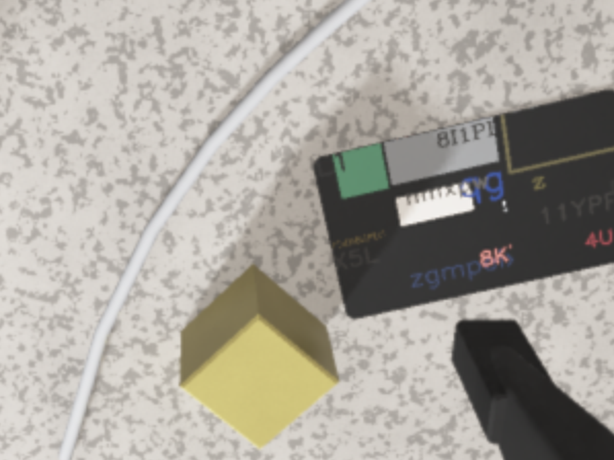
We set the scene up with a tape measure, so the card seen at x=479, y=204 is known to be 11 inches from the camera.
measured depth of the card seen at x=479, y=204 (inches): 11
